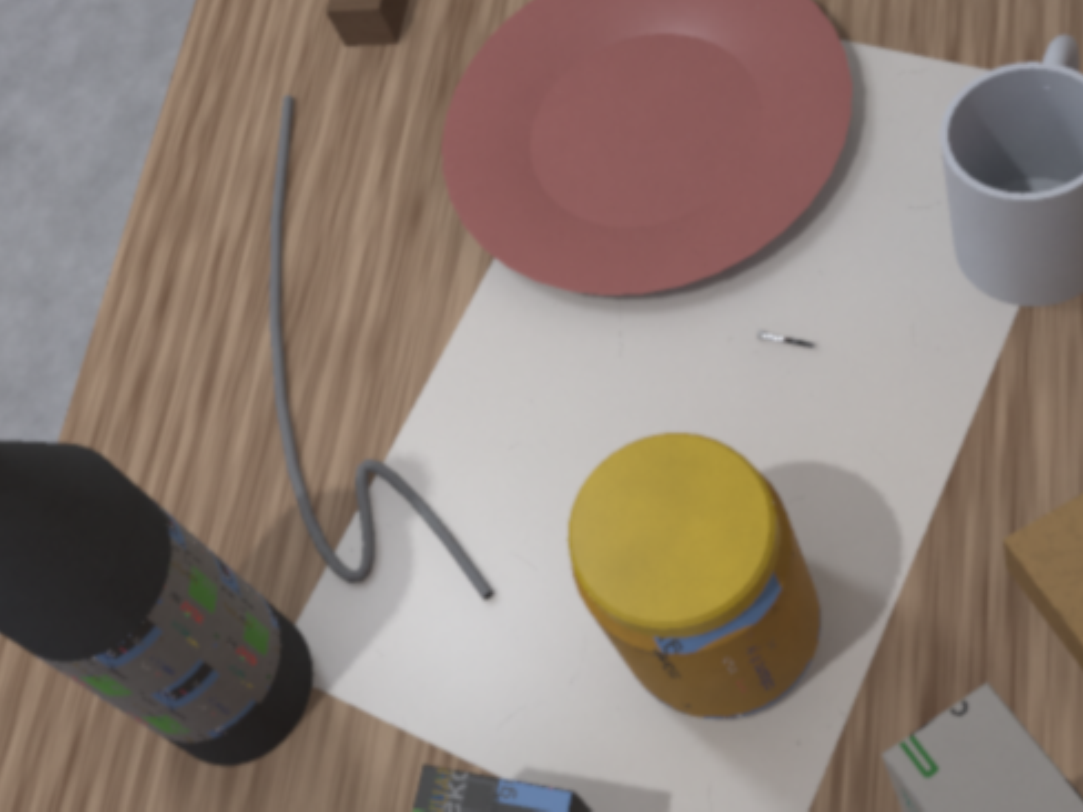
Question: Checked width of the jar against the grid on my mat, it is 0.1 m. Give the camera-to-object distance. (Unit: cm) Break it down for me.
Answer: Physical span = 10.0 cm (given)
Edge pixels: (599, 624), (792, 528)
Apparent span = √((792 - 599)² + (624 - 528)²) = 216 px
Focal length ≈ 1700 px
Depth = focal length · physical span / apparent span = 1700 · 10.0 / 216 = 78.7 cm
